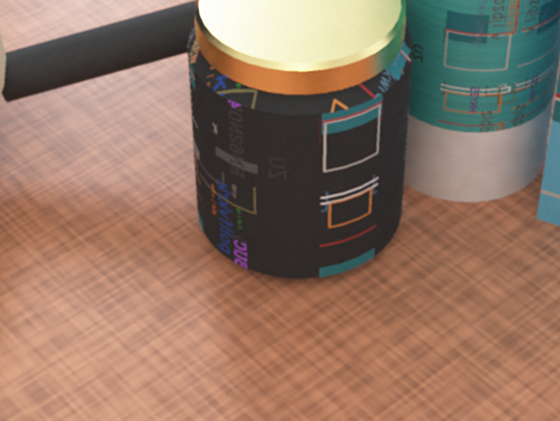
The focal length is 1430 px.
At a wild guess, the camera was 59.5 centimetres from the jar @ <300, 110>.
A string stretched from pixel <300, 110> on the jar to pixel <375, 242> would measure 8.7 centimetres.
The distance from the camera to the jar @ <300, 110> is 53.2 centimetres.
